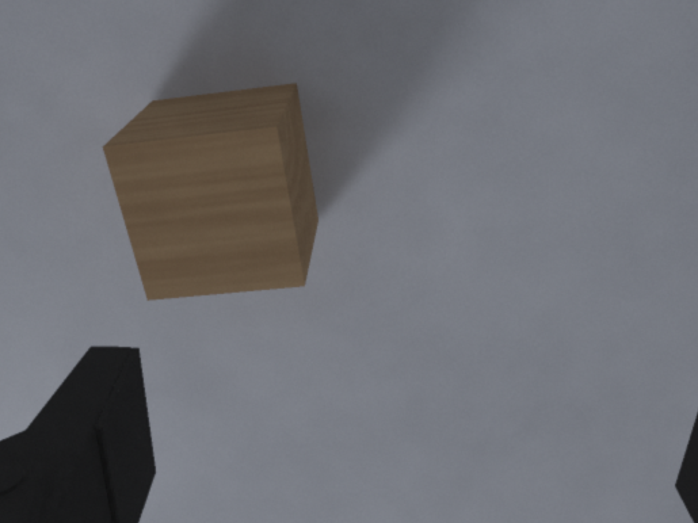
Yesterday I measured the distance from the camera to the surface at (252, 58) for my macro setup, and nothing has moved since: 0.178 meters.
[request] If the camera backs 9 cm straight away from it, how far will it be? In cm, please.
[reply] 26.8 cm.
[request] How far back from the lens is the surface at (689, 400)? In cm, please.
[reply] 21.6 cm.
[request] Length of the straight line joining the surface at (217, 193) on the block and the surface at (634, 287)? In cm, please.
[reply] 11.6 cm.
